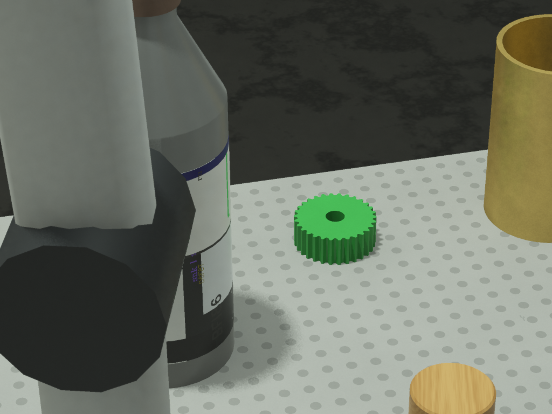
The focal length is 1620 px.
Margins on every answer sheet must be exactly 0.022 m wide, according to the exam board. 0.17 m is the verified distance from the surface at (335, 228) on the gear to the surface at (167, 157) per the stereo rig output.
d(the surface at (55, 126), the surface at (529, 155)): 0.366 m
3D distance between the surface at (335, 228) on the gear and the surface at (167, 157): 0.17 m
